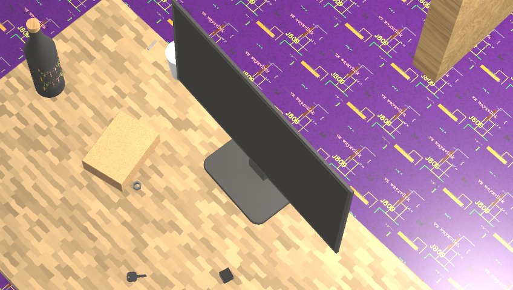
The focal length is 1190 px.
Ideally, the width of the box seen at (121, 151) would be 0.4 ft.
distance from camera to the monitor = 8.9 ft
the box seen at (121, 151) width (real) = 0.5 ft
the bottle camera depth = 9.3 ft
